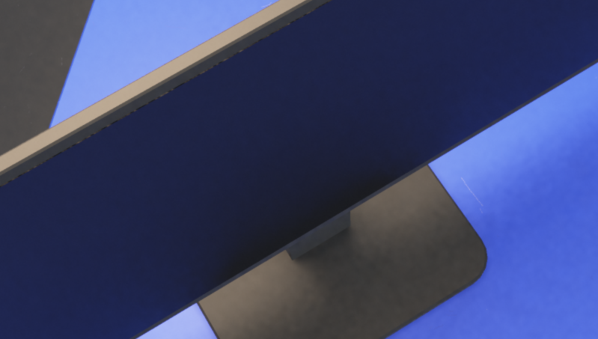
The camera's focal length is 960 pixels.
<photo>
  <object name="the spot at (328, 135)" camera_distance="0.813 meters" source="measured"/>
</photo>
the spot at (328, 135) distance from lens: 0.813 meters.
